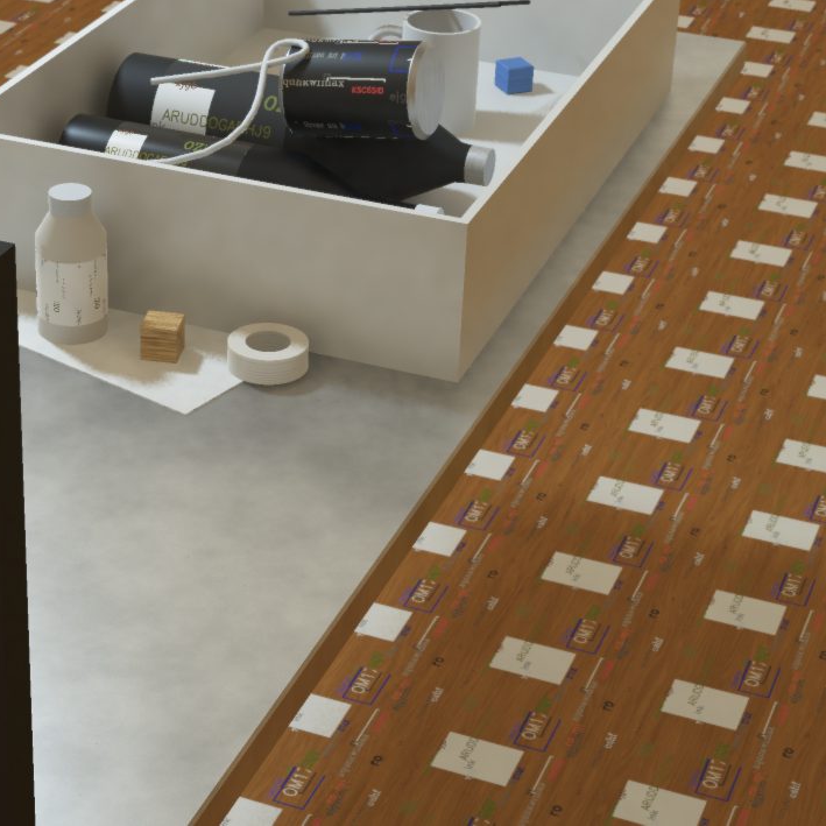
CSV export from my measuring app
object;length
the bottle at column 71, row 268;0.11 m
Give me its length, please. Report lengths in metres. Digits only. 0.11
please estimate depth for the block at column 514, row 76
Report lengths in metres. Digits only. 1.98
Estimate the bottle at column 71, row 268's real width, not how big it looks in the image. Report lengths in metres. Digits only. 0.05
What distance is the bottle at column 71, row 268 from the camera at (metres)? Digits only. 1.55
